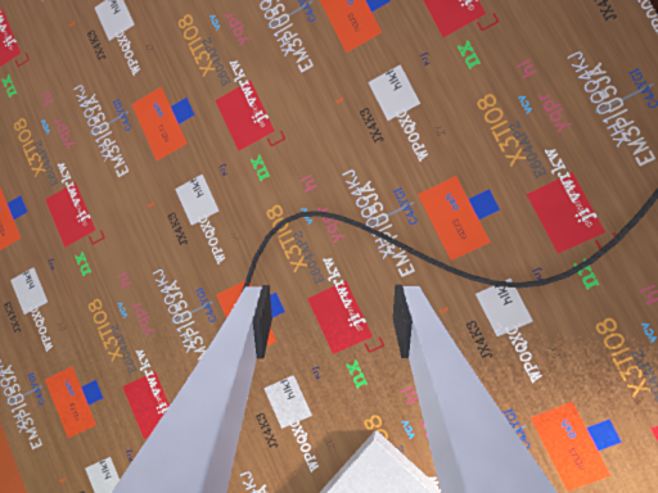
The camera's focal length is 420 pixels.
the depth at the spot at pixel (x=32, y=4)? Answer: The spot at pixel (x=32, y=4) sits 47.6 centimeters from the camera.
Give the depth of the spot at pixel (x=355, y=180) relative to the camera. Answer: Along the camera's viewing axis, the spot at pixel (x=355, y=180) is 40.7 centimeters out.
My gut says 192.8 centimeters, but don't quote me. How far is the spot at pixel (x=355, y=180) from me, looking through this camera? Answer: Relative to the camera, the spot at pixel (x=355, y=180) sits at a depth of 40.7 centimeters.
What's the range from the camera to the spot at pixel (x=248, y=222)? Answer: The depth of the spot at pixel (x=248, y=222) is 42.6 centimeters.
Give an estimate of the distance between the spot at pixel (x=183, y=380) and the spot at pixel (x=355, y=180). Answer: Measured point to point, the spot at pixel (x=183, y=380) and the spot at pixel (x=355, y=180) are 27.2 centimeters apart.
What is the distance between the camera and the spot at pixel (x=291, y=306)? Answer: The scene depth at the spot at pixel (x=291, y=306) is 41.7 centimeters.
